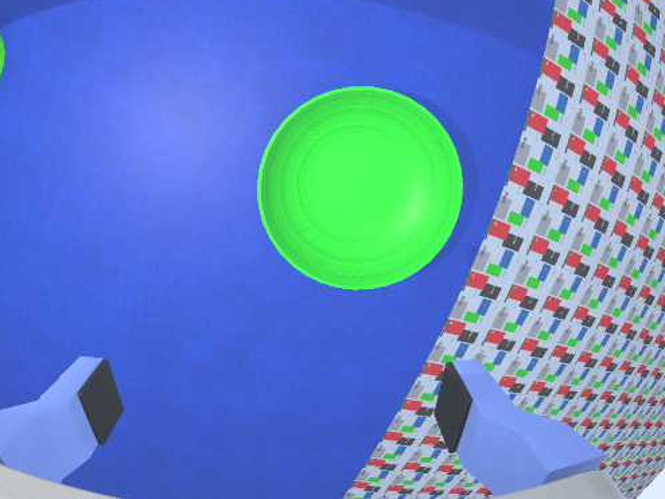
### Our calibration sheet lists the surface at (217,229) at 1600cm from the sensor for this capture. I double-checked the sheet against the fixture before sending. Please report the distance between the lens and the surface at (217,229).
About 38.4cm, going by the photo. Is 1600cm a typo?

